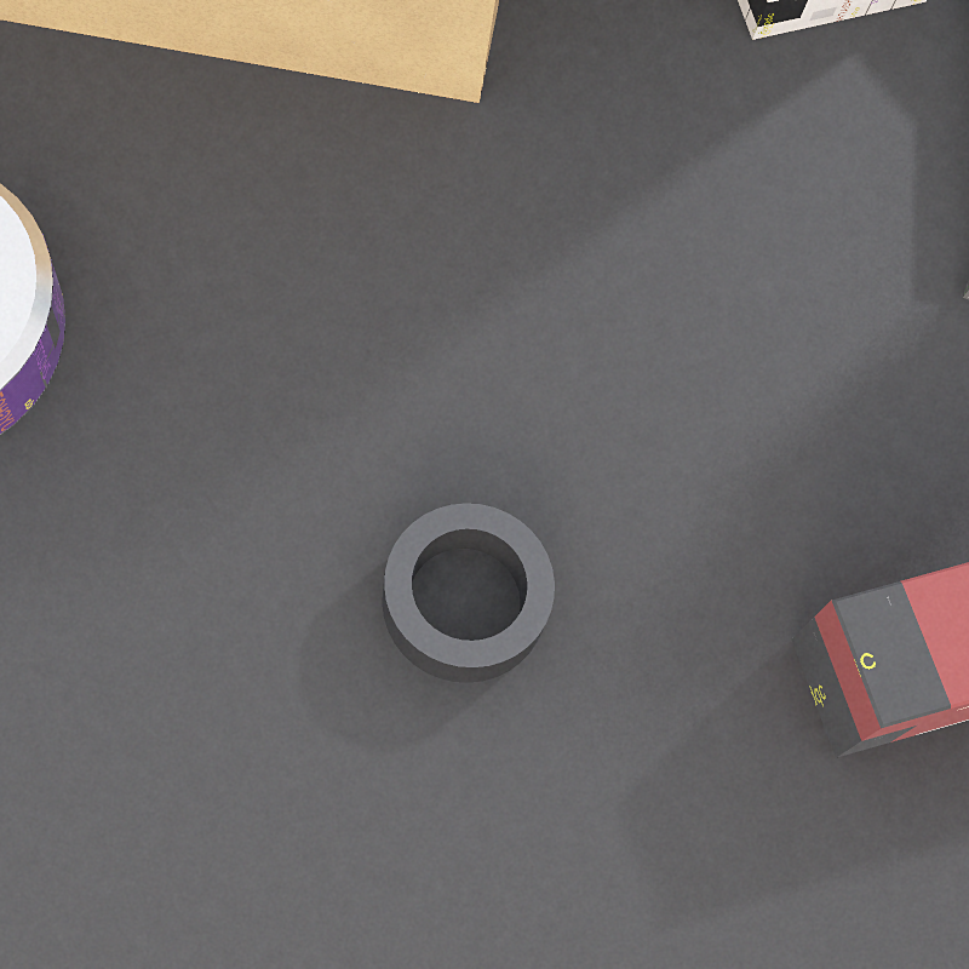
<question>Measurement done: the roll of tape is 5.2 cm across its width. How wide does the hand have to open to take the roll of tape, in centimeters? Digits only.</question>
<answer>5.2</answer>
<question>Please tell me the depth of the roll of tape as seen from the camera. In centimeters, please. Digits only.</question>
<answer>56.7</answer>
